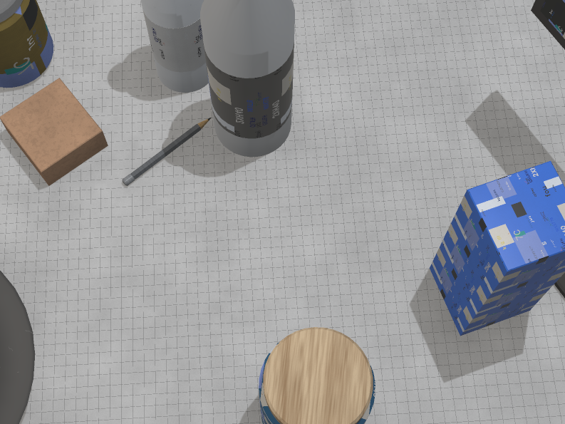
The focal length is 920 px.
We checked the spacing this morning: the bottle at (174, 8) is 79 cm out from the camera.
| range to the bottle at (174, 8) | 79 cm |
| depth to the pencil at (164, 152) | 88.9 cm |
